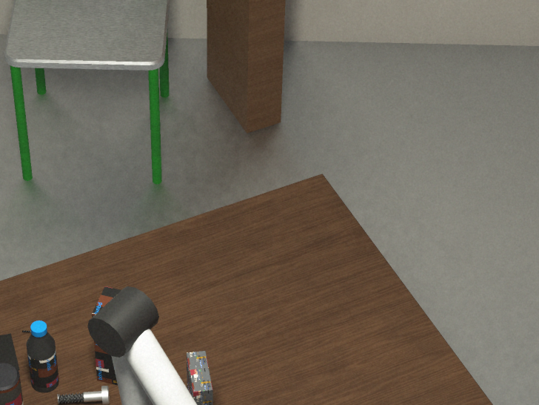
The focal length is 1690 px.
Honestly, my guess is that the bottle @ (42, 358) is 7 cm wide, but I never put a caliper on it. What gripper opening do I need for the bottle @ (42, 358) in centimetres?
5 cm
